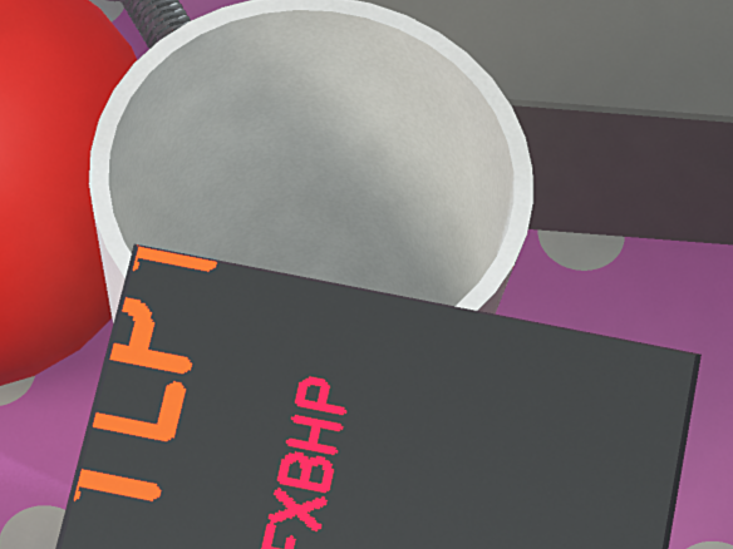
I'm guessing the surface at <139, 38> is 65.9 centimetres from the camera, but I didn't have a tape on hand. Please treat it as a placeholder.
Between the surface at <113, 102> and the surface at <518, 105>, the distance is 10.5 centimetres.
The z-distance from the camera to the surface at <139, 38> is 79.1 centimetres.
